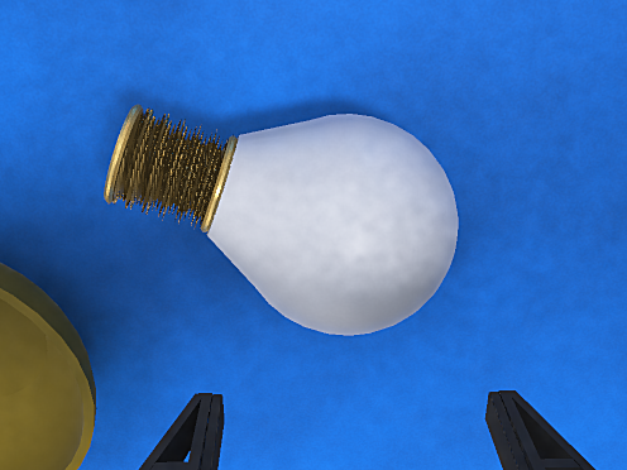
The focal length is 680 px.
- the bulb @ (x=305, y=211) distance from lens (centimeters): 14.9
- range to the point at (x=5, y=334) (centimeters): 21.8
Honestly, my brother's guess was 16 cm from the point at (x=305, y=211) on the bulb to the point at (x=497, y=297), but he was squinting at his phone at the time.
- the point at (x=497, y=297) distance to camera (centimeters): 22
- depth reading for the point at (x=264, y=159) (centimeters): 15.5
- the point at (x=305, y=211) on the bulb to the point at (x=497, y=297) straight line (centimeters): 9.7
